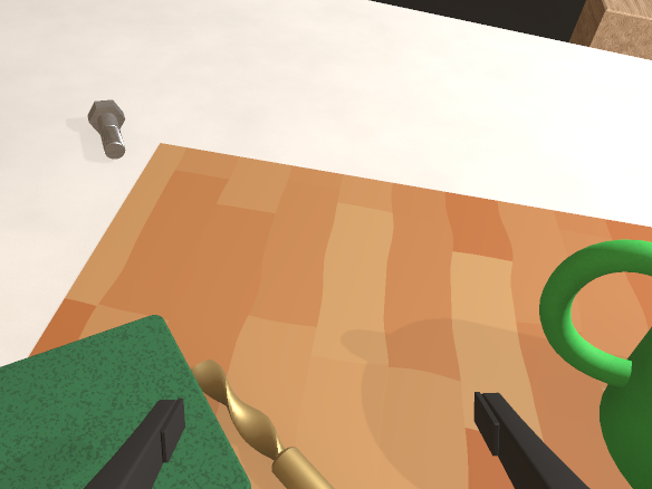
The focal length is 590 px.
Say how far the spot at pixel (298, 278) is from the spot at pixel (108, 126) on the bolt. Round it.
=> 13 cm.
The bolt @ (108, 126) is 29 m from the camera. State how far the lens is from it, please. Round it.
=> I think there's been a mix-up: it looks like 29 cm, not 29 m.
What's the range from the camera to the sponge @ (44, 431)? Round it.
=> 16 cm.
